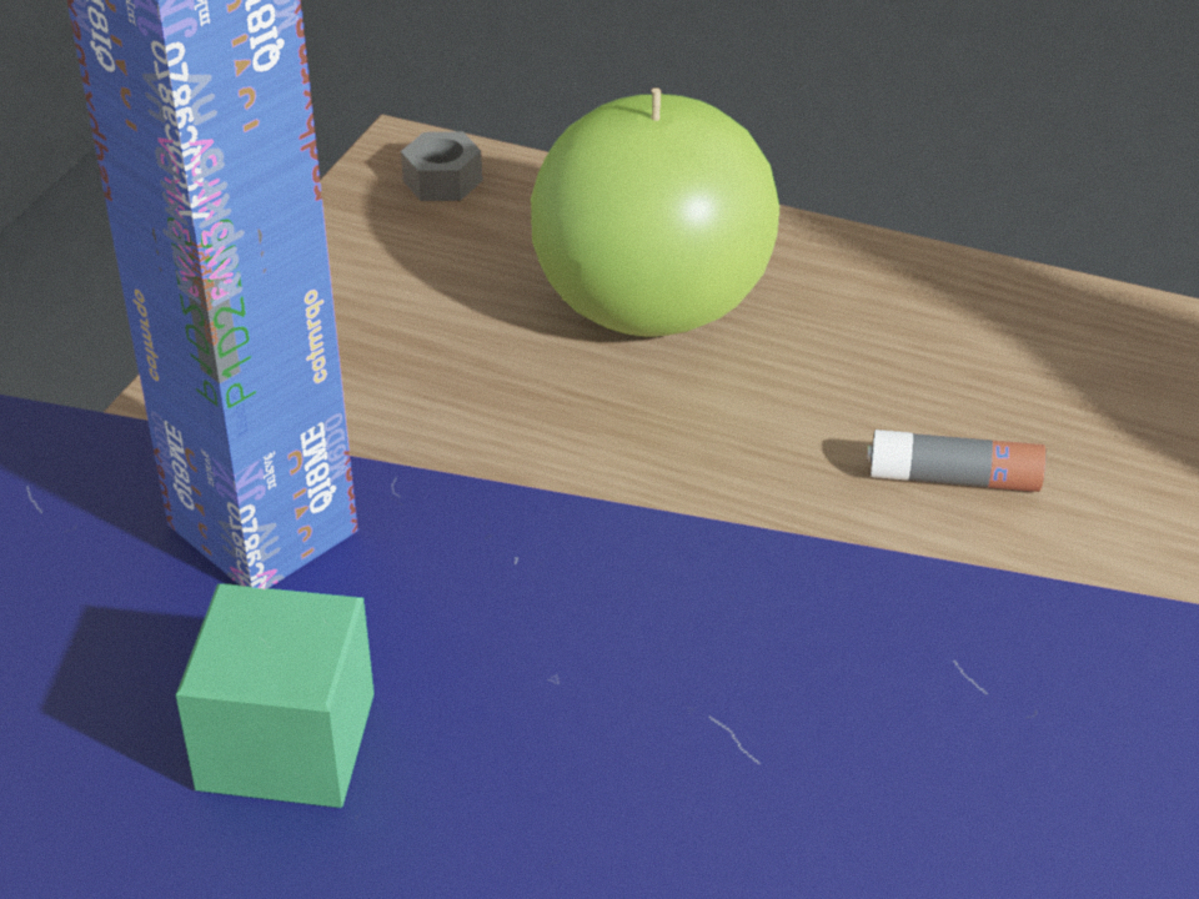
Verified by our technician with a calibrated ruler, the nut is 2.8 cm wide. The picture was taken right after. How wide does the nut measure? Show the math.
Real span = 2.8 cm (your figure)
No estimate is needed, so the answer is 2.8 cm.
